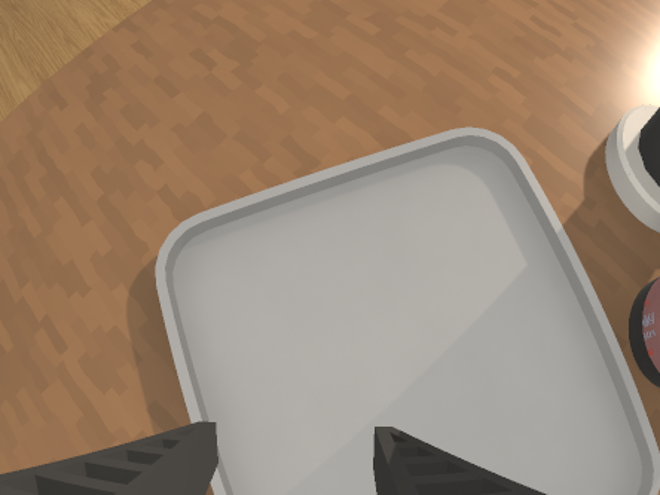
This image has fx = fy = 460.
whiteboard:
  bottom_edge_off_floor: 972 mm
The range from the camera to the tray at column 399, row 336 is 224 mm.
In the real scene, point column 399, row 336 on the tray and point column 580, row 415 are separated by 105 mm, point to point.
